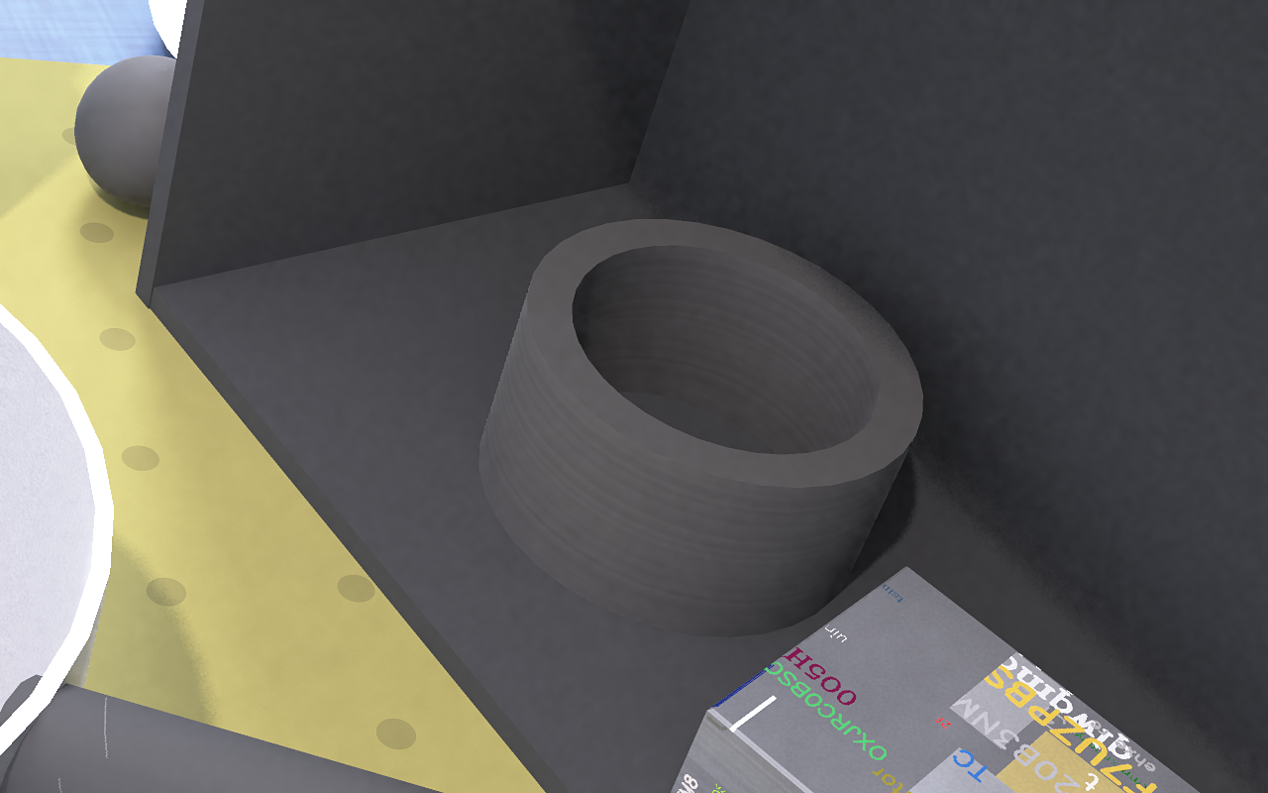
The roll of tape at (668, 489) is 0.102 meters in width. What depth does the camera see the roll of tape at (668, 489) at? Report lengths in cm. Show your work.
True size ≈ 10.2 cm (your figure)
Endpoints: (504, 368), (888, 490)
Apparent size = √((888 - 504)² + (490 - 368)²) = 403 px
Focal length ≈ 2200 px
Distance = focal length · true size / apparent size = 2200 · 10.2 / 403 = 55.7 cm
